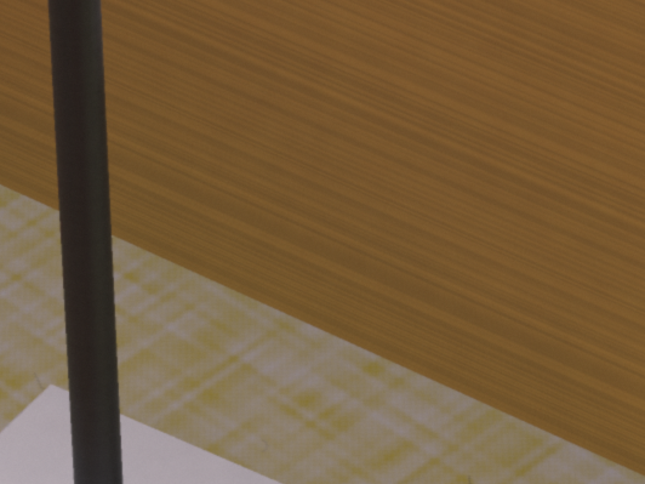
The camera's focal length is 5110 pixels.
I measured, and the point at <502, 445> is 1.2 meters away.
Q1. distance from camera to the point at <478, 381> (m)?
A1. 1.2 meters

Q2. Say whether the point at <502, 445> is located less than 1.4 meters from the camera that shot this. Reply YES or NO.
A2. YES

